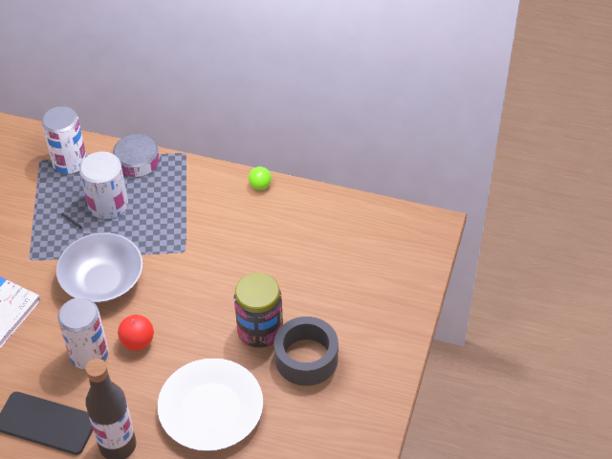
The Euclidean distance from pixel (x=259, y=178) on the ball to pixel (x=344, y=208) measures 0.17 metres.
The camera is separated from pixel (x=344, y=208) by 2.25 metres.
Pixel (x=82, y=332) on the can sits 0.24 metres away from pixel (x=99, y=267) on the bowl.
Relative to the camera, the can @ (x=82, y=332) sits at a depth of 1.98 metres.
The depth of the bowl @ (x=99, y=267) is 2.2 metres.
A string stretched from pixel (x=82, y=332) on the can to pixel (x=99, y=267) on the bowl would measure 0.24 metres.
